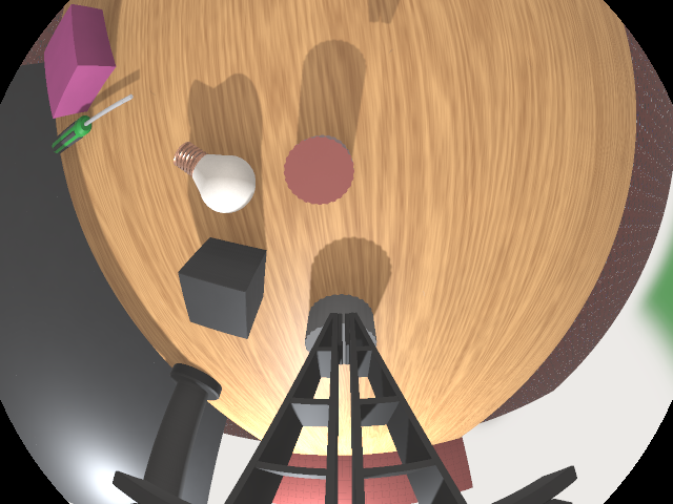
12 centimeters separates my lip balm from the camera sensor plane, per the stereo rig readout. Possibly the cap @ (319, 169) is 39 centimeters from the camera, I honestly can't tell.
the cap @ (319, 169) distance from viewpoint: 10 centimeters
